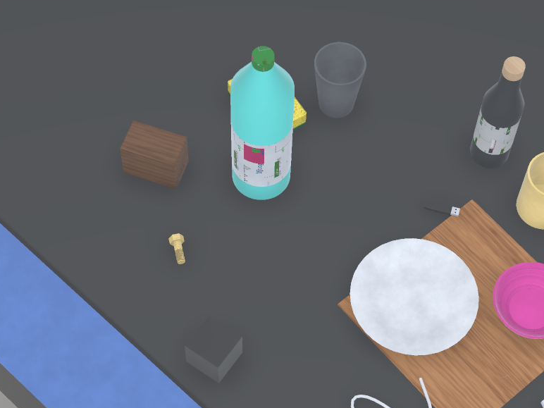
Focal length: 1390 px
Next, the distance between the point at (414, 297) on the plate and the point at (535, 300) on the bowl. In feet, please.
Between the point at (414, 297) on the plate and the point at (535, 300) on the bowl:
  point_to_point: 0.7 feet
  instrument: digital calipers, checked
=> 0.7 feet
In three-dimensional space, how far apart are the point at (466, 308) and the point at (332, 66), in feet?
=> 1.7 feet
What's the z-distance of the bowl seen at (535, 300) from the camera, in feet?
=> 8 feet
